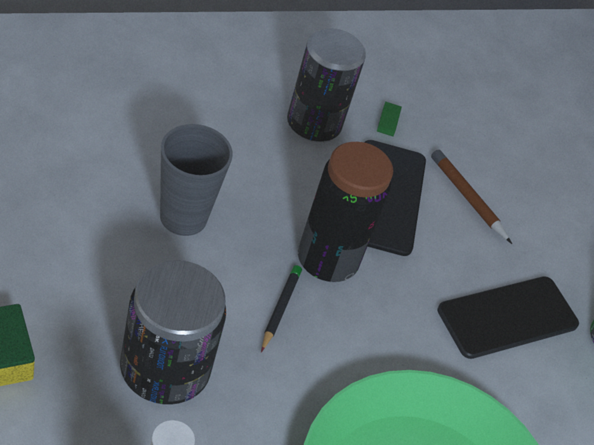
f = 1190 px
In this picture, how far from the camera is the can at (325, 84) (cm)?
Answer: approximately 130.2cm
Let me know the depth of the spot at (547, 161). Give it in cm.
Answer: approximately 143.2cm
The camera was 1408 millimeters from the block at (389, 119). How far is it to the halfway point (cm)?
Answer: 70.4cm
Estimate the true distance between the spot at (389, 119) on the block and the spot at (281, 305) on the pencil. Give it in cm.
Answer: approximately 31.4cm
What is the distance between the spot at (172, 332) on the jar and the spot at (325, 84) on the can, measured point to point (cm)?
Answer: approximately 39.2cm
